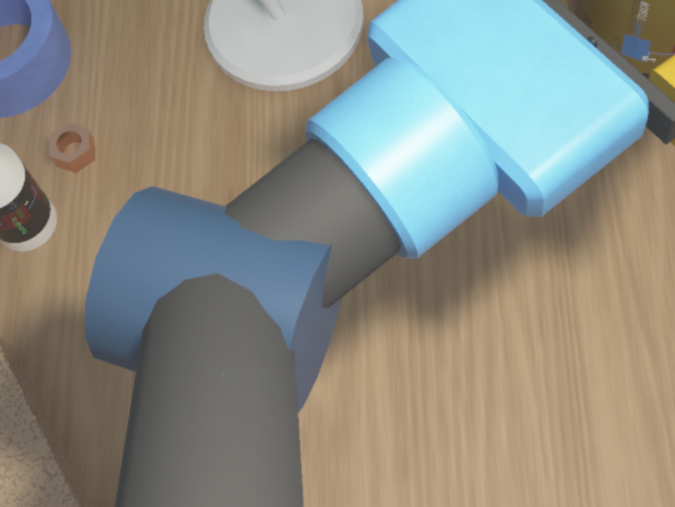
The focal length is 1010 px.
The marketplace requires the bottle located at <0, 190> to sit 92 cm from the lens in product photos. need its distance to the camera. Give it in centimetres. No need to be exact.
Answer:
68 cm.
